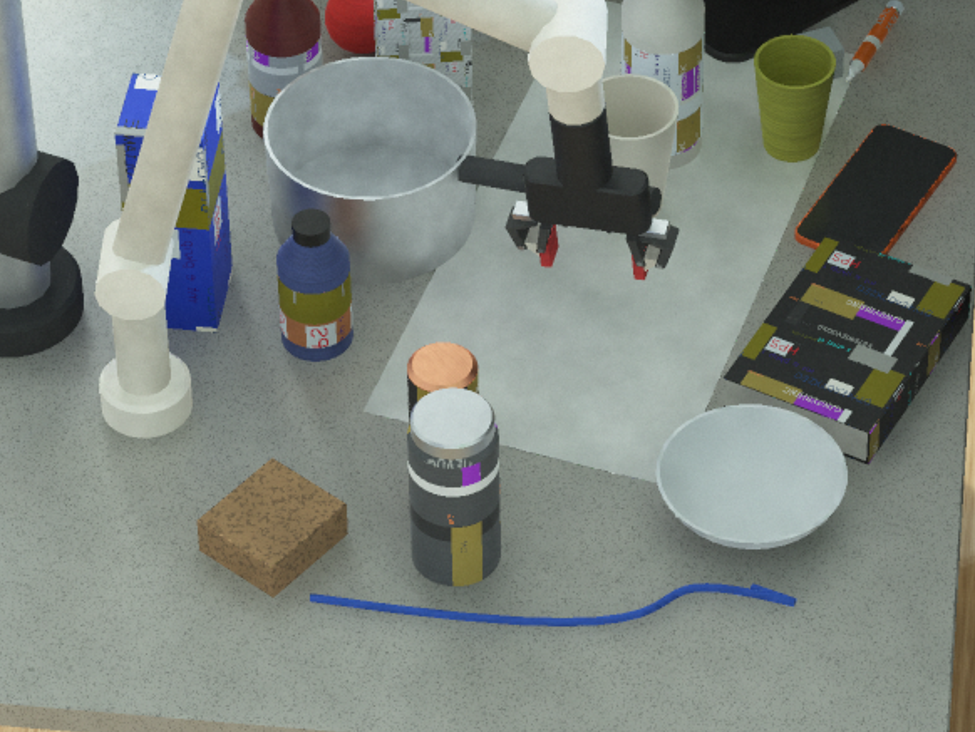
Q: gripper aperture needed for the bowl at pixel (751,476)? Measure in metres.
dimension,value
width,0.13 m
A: 0.13 m.
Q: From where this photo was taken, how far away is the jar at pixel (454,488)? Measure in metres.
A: 3.11 m.
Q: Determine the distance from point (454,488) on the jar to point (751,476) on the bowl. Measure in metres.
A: 0.25 m.
